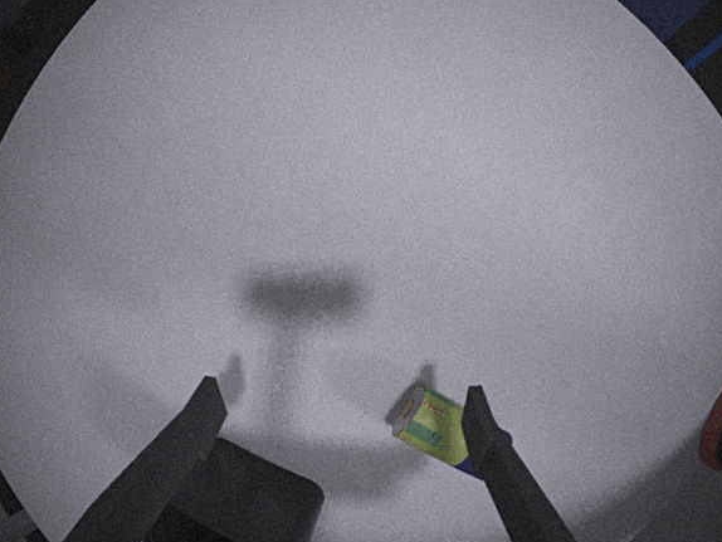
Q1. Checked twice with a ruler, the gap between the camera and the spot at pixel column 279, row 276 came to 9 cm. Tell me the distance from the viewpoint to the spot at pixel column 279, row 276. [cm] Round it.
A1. 9 cm

